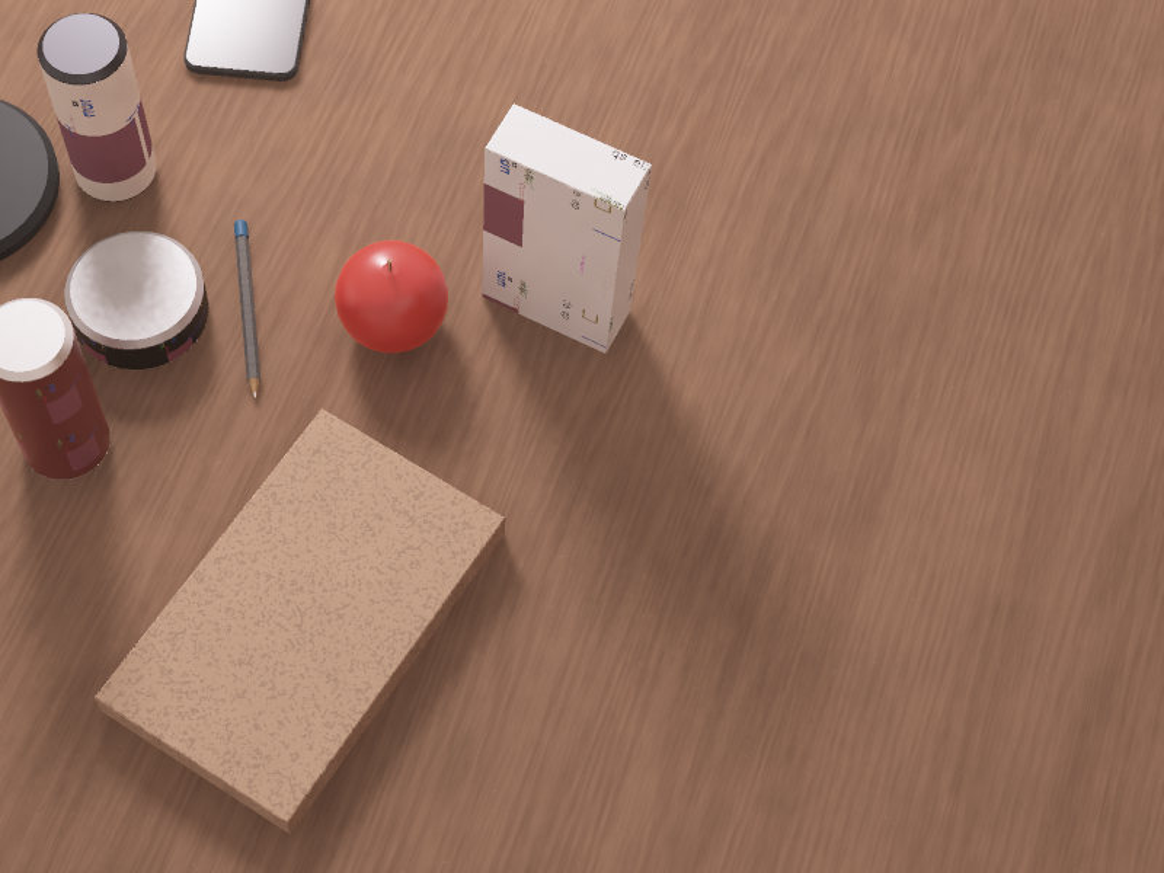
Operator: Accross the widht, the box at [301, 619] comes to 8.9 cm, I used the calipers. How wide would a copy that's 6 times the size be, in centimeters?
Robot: 53.4
